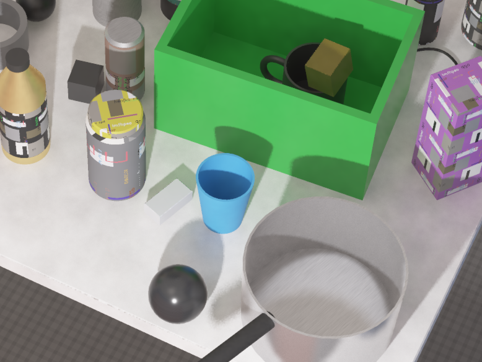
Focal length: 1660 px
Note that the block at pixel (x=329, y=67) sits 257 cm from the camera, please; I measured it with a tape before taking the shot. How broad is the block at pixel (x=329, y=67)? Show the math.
Depth: about 257.0 cm (from the question)
Edges: (312, 55), (346, 79)
Apparent size = sqrt((346 - 312)^2 + (79 - 55)^2) = 42 px
True size = depth * apparent size / focal length = 257.0 * 42 / 1660 = 6.5 cm
